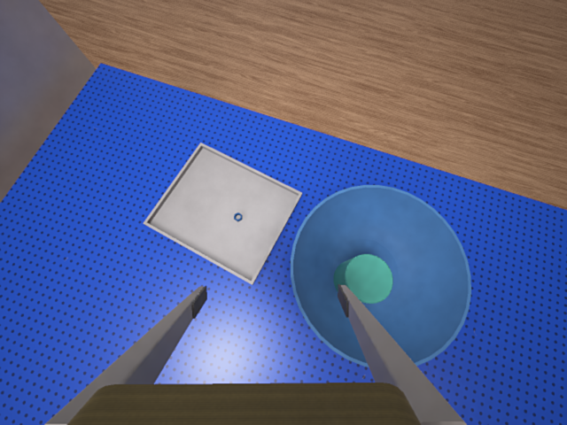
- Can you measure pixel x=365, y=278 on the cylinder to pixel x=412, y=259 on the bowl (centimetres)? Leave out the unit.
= 9.5
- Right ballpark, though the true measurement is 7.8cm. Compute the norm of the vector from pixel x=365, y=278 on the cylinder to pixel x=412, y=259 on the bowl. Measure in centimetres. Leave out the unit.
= 7.8
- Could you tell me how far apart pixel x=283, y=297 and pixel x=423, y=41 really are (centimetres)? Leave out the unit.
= 119.7
